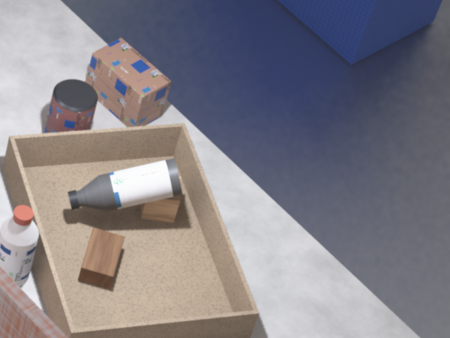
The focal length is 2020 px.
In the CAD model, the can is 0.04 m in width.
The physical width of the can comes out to 0.04 m.
